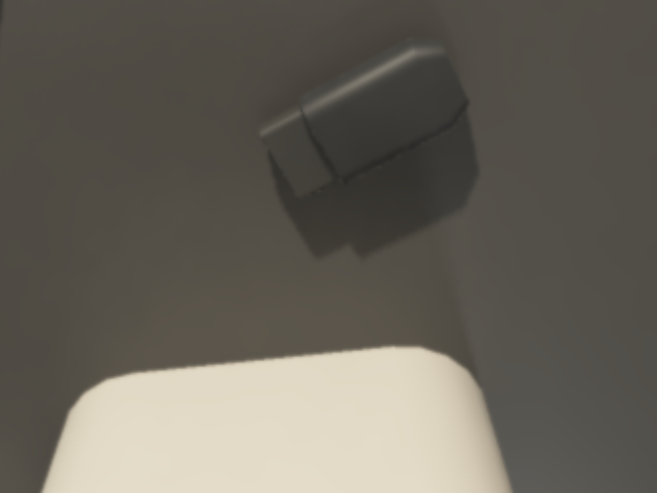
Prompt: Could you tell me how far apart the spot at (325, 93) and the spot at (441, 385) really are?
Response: ~8.4 cm.

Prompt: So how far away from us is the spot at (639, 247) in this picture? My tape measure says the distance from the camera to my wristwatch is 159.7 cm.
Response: ~25.9 cm.

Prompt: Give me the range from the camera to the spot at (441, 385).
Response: ~25.6 cm.

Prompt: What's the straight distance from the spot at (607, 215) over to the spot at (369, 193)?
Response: ~6.3 cm.

